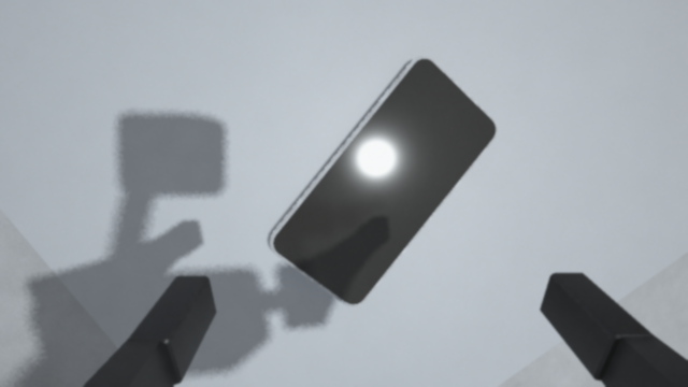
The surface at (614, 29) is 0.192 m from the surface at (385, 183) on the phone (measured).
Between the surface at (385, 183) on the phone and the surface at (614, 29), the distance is 0.192 m.
